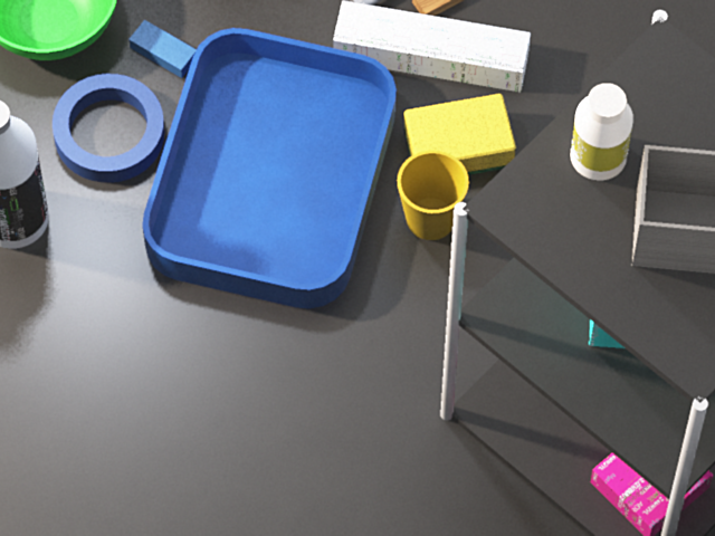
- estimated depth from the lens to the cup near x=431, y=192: 10.1 ft
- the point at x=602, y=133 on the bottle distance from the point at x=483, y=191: 0.4 ft
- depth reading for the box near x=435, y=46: 10.2 ft
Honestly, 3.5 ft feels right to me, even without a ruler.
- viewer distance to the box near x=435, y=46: 10.2 ft
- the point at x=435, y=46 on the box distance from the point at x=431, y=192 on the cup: 0.5 ft
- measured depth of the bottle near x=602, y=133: 8.4 ft
